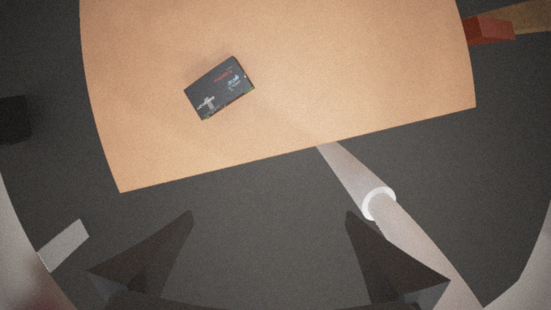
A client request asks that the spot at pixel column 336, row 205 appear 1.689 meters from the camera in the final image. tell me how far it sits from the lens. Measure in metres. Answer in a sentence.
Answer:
Relative to the camera, the spot at pixel column 336, row 205 sits at a depth of 1.514 meters.
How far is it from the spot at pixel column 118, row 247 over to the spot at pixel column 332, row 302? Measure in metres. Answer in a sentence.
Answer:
The distance from the spot at pixel column 118, row 247 to the spot at pixel column 332, row 302 is 2.211 meters.
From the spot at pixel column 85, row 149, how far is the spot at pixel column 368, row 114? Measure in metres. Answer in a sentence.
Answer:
The spot at pixel column 85, row 149 and the spot at pixel column 368, row 114 are 2.09 meters apart.
